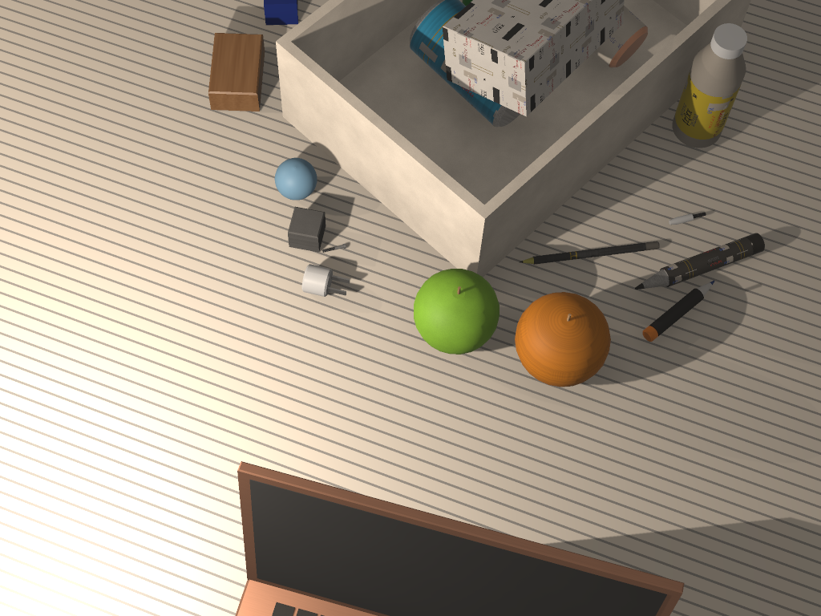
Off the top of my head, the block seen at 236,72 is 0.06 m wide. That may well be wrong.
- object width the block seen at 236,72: 0.05 m
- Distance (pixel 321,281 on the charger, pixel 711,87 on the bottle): 0.4 m
